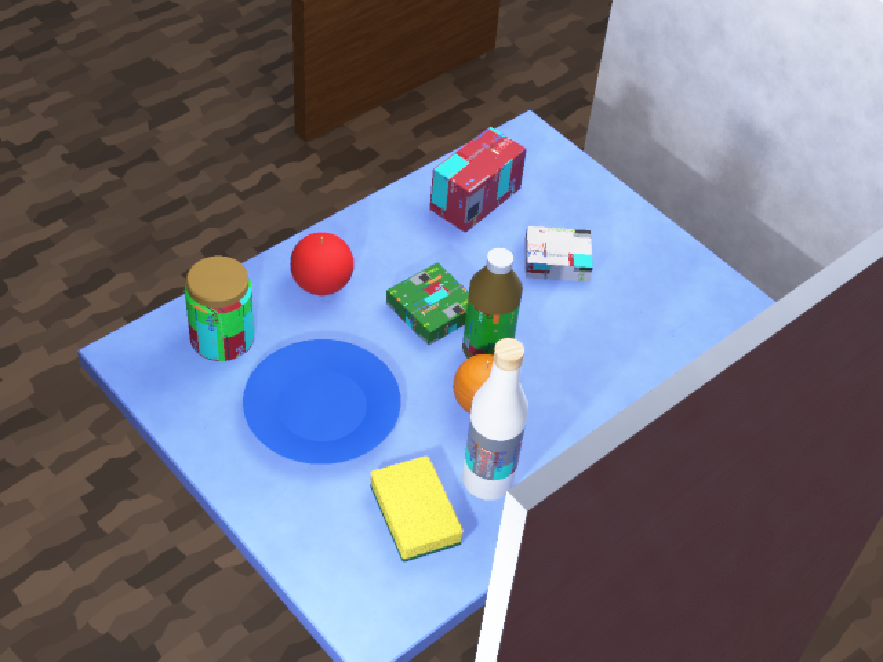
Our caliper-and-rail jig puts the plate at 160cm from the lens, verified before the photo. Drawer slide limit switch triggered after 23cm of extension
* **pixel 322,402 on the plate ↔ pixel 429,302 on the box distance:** 19cm
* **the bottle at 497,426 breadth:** 6cm
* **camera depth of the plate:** 160cm
